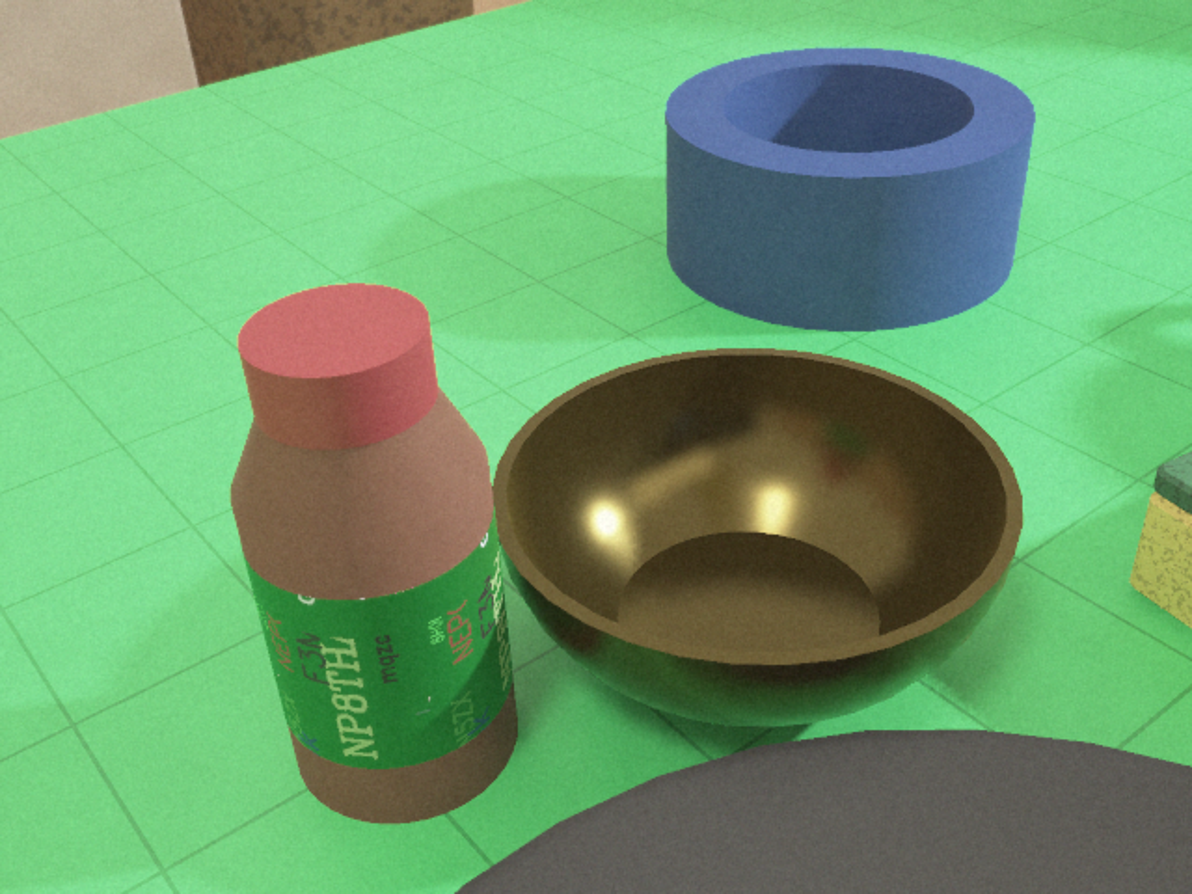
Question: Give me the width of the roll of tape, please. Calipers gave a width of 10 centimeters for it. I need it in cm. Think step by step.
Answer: Real span ≈ 10.0 cm (your figure)
So the width is 10.0 cm.
